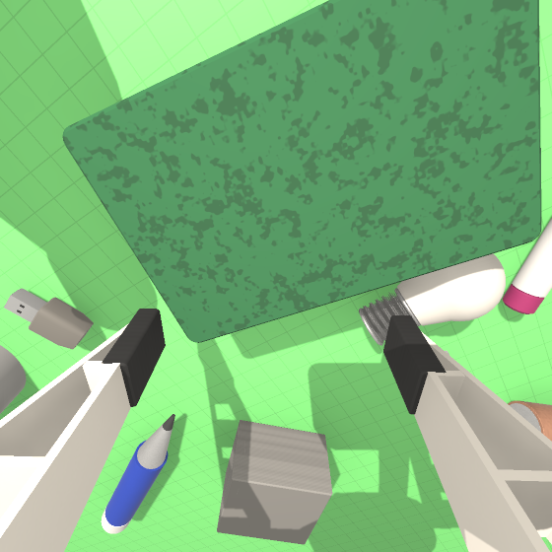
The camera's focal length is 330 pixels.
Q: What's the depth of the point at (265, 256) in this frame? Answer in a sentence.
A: In camera coordinates, the point at (265, 256) has a depth of 9cm.
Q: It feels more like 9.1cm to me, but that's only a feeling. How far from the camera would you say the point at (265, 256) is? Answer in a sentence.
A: The camera is separated from the point at (265, 256) by 9cm.
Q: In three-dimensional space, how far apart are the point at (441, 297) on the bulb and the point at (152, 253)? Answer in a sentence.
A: In the real scene, the point at (441, 297) on the bulb and the point at (152, 253) are separated by 9.2cm, point to point.
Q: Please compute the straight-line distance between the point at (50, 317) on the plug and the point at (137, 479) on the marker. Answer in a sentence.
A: The distance from the point at (50, 317) on the plug to the point at (137, 479) on the marker is 10.2cm.
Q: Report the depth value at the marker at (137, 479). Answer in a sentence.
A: The marker at (137, 479) sits 17.5cm from the camera.
